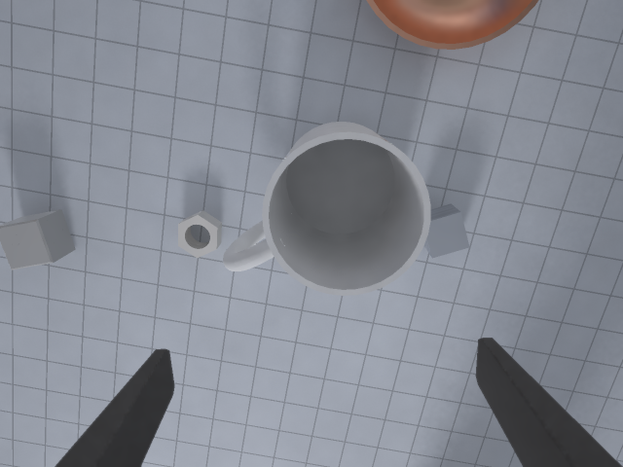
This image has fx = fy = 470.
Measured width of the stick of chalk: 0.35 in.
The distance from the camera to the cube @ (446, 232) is 11 in.
